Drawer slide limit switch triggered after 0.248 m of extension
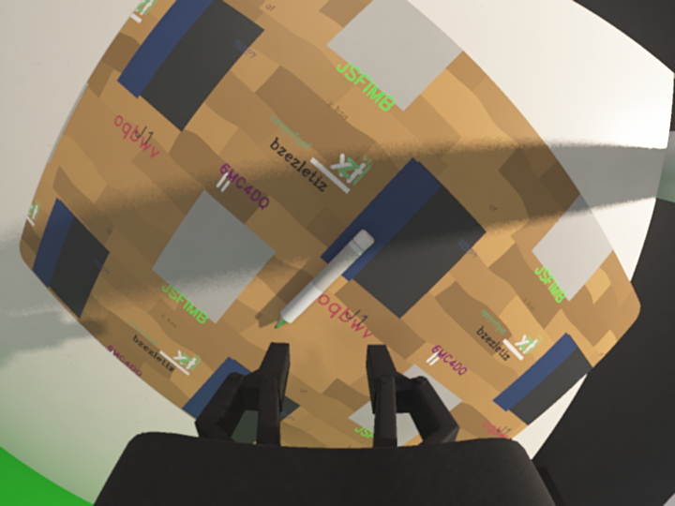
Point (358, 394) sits 0.306 m from the camera.
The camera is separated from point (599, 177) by 0.241 m.
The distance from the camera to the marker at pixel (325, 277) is 0.258 m.
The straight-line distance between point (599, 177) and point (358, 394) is 0.305 m.
